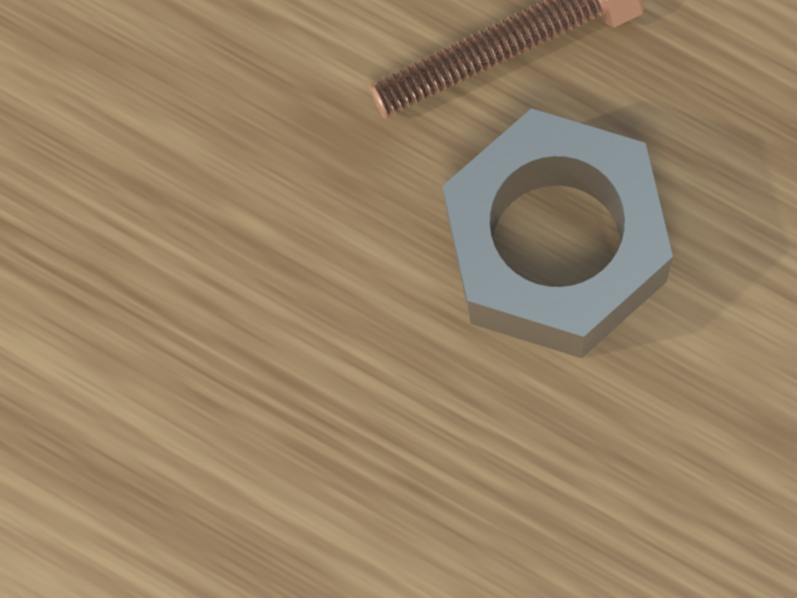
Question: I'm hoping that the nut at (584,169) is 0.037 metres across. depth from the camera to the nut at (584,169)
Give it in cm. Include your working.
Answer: Physical size ≈ 3.9 cm
Opposite edges: (455, 255), (661, 210)
Apparent size = sqrt((661 - 455)^2 + (255 - 210)^2) = 211 px
Focal length ≈ 2320 px
Depth = focal length * physical size / apparent size = 2320 * 3.9 / 211 = 42.9 cm
